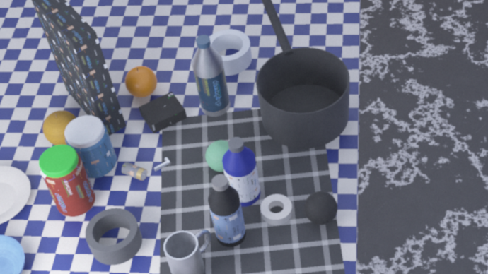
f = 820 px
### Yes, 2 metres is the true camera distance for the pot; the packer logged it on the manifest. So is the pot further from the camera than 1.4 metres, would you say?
yes

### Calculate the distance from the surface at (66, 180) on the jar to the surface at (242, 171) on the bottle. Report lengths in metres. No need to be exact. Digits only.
0.4

